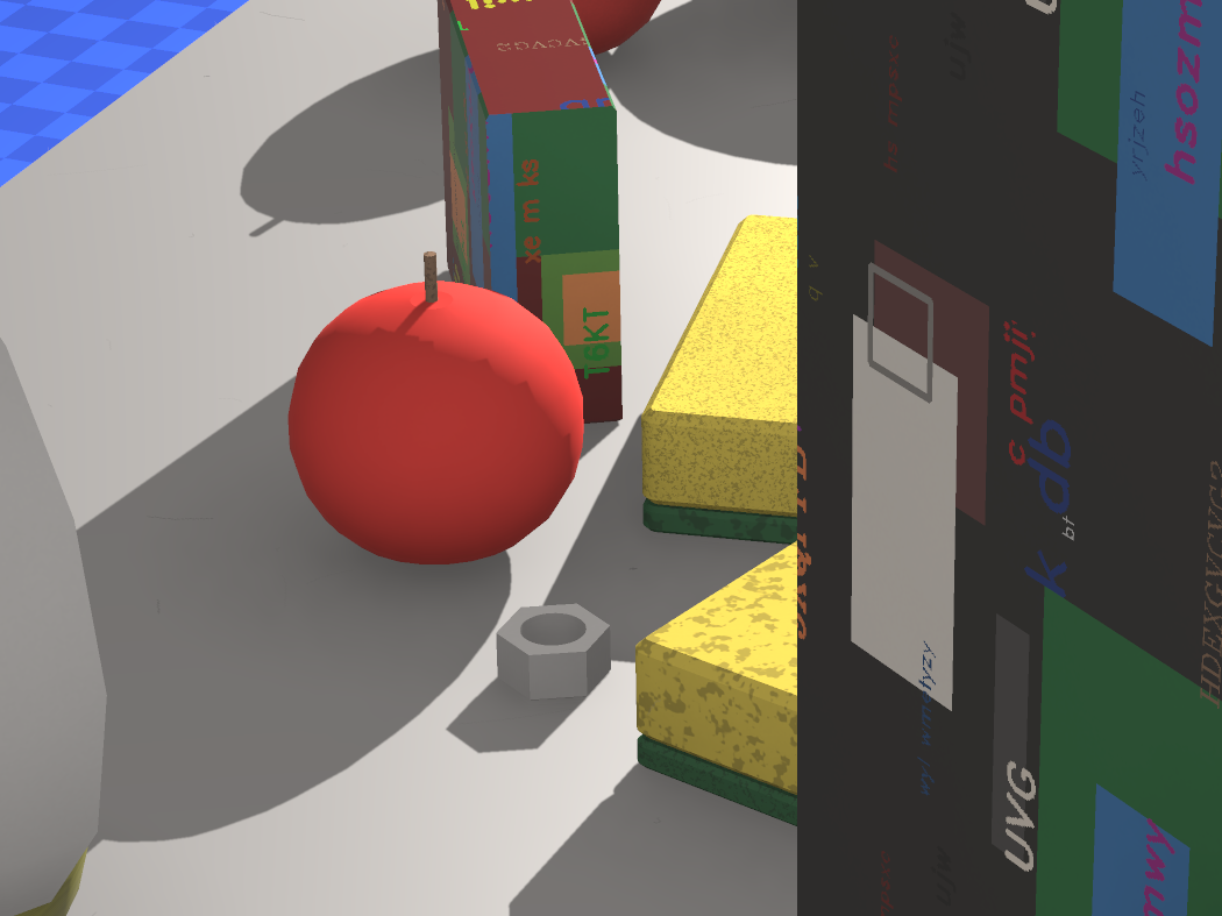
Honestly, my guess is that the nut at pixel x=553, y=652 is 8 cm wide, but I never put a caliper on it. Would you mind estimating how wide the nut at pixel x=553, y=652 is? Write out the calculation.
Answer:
Depth ≈ 90.1 cm
Edge pixels: (497, 655), (610, 648)
Apparent size = √((610 - 497)² + (655 - 648)²) = 113 px
Focal length ≈ 4650 px
Real size = depth · apparent size / focal length = 90.1 · 113 / 4650 = 2.2 cm
